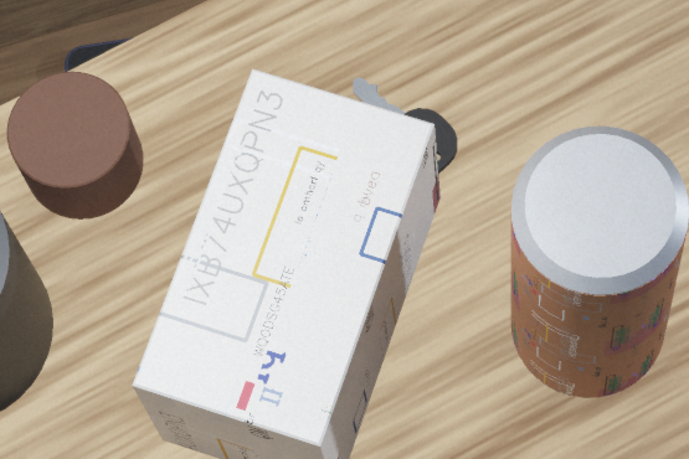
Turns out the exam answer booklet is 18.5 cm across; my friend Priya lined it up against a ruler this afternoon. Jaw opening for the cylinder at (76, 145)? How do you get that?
Distance from the camera ≈ 88.5 cm
Endpoints: (21, 172), (130, 118)
Size in the image = √((130 - 21)² + (172 - 118)²) = 122 px
Focal length ≈ 2580 px
Real size = distance from the camera × size in the image / focal length = 88.5 × 122 / 2580 = 4.2 cm
